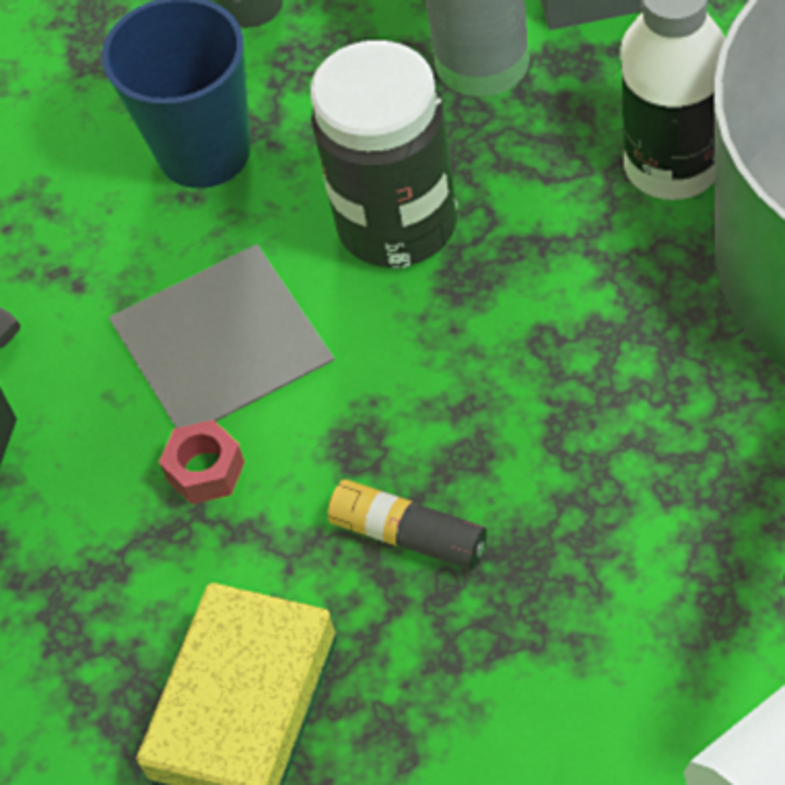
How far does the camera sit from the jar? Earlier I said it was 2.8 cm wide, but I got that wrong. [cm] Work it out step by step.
Real span: about 5.8 cm
Edge pixels: (323, 166), (446, 142)
Apparent span = sqrt((446 - 323)^2 + (166 - 142)^2) = 125 px
Focal length: about 1970 px
Depth = focal length * real span / apparent span = 1970 * 5.8 / 125 = 91.4 cm
